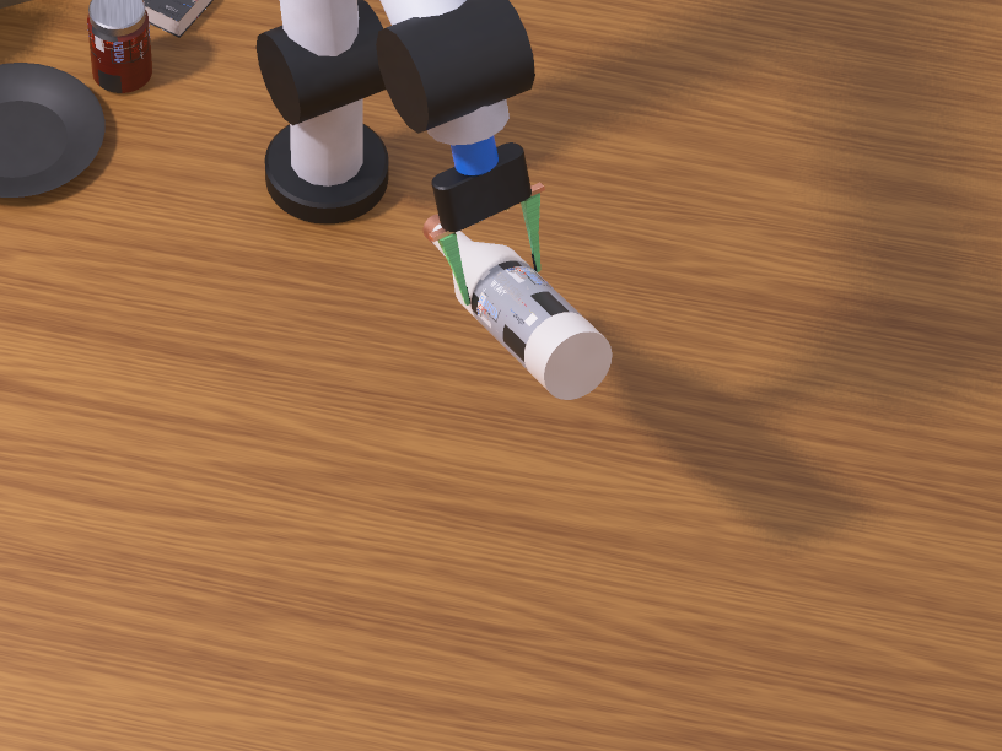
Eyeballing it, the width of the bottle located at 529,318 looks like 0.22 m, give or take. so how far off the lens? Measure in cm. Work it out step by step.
Physical size ≈ 7.4 cm
Edges: (496, 339), (549, 286)
Size in pixels = √((549 − 496)² + (339 − 286)²) = 75 px
Focal length ≈ 3190 px
Distance = focal length × physical size / size in pixels = 3190 × 7.4 / 75 = 314.7 cm
